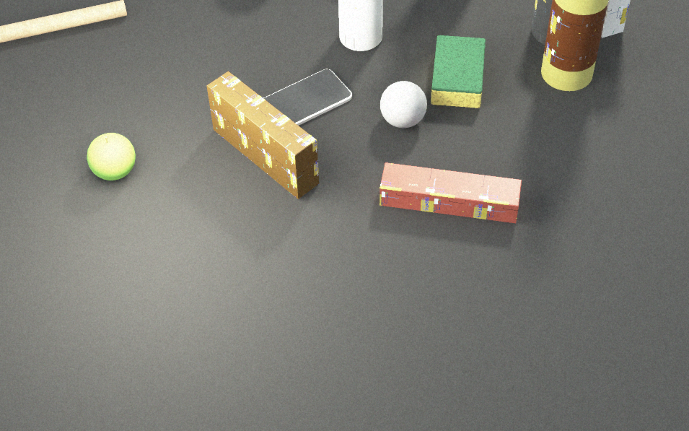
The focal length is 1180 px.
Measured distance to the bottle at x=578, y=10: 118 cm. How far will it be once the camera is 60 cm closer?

58 cm

